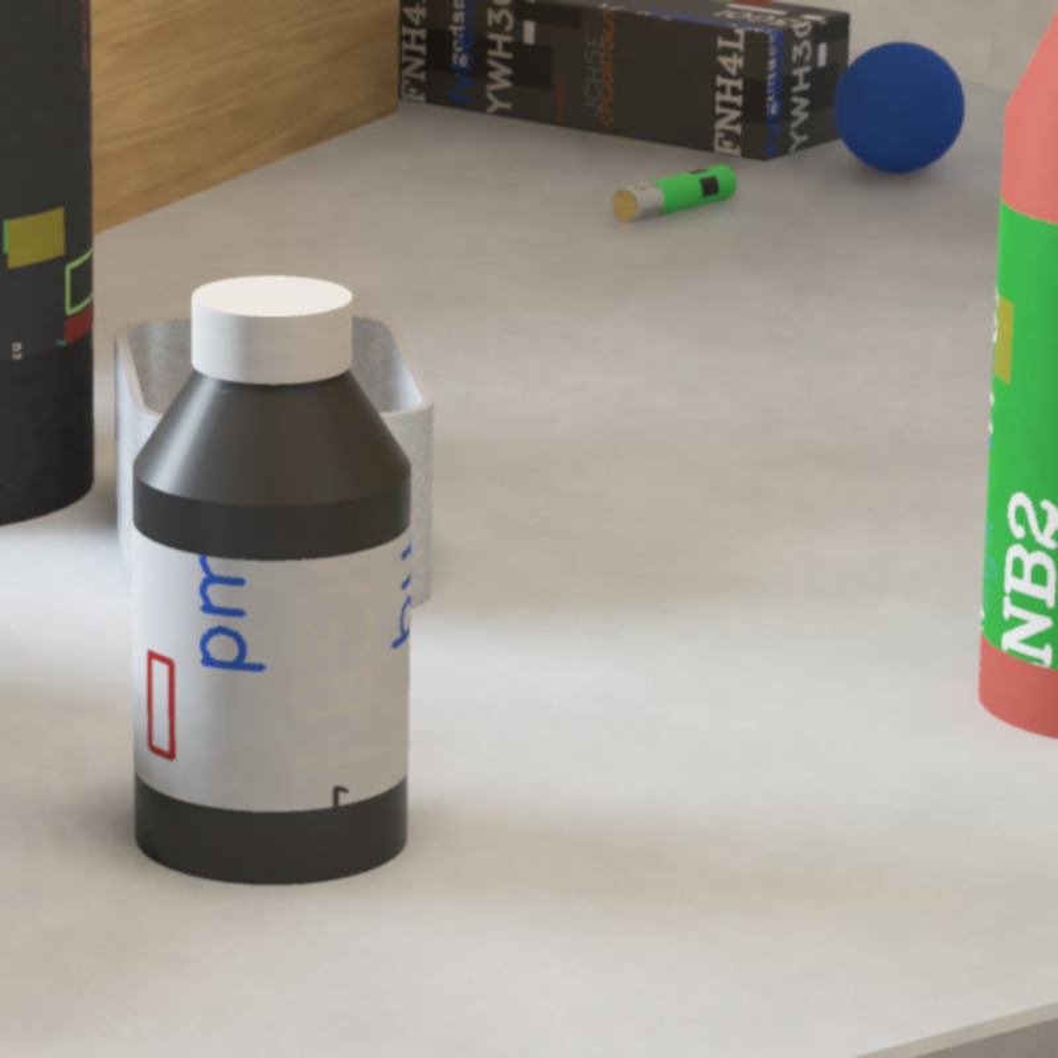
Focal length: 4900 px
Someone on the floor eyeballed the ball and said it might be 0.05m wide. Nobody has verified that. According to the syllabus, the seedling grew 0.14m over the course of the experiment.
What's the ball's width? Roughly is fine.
0.04m.
